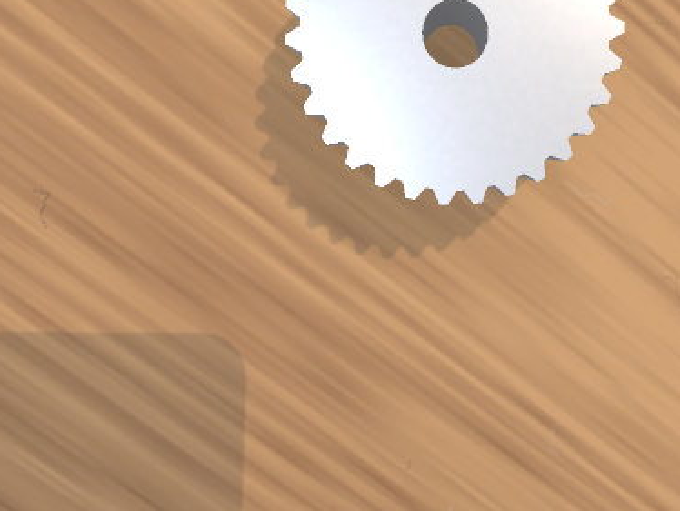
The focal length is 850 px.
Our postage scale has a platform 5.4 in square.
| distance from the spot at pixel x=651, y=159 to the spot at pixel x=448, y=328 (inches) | 1.1 |
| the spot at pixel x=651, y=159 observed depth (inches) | 3.5 |
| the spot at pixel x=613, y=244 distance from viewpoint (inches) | 3.6 |
